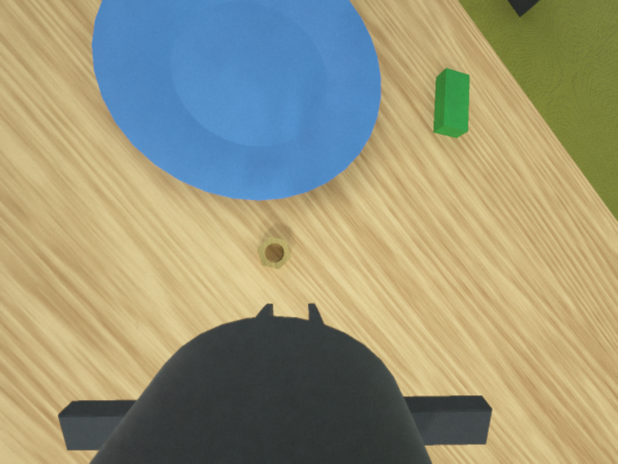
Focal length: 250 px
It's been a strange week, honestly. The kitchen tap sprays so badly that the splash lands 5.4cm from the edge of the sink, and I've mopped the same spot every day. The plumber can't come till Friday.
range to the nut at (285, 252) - 22.1cm
